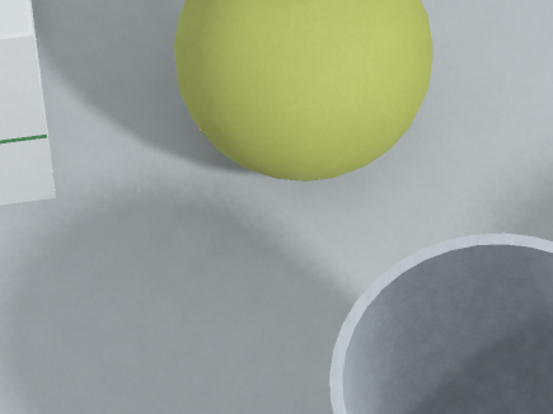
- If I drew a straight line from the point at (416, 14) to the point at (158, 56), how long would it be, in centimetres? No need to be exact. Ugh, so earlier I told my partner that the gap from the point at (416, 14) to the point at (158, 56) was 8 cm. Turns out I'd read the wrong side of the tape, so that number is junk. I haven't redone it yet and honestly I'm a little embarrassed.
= 9
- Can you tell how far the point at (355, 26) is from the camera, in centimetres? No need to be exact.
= 118
